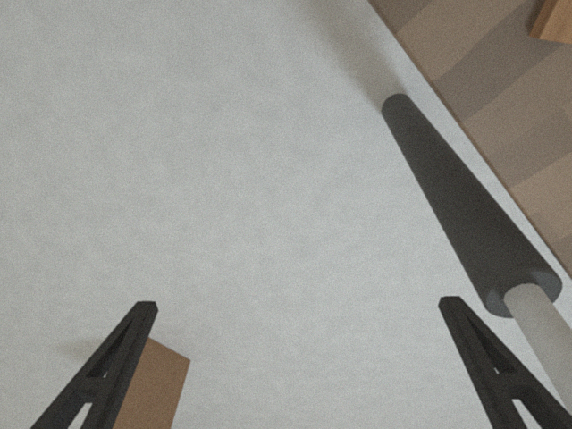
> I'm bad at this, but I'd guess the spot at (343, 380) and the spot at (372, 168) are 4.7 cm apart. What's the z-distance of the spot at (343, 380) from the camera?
183.3 cm
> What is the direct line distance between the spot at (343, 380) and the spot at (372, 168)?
124.6 cm
